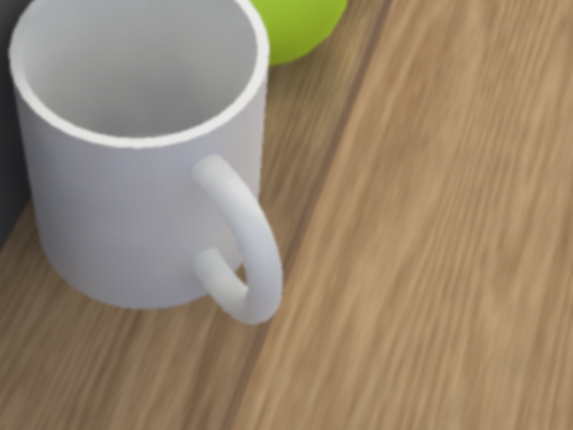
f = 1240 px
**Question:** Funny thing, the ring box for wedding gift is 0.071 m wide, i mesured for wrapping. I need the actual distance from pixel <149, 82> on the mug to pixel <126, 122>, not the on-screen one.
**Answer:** ~0.022 m

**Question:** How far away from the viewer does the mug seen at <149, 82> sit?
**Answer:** The depth is 0.416 m.

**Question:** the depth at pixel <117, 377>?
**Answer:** Looks like 0.383 m.

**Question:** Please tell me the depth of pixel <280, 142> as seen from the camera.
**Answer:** About 0.443 m.

